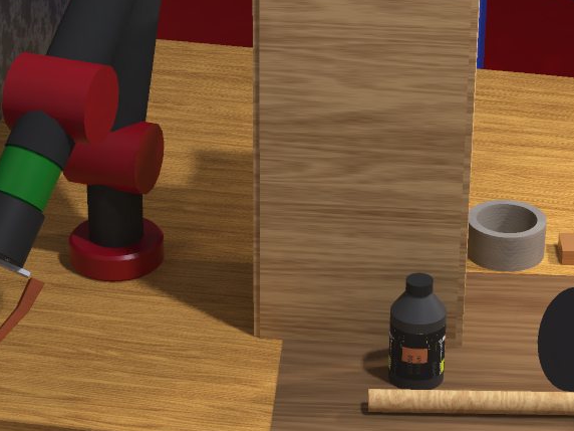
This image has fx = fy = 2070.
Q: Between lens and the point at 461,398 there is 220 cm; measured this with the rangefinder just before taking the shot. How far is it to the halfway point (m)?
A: 1.1
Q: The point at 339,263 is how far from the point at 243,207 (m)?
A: 0.36
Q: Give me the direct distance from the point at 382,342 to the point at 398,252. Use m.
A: 0.12
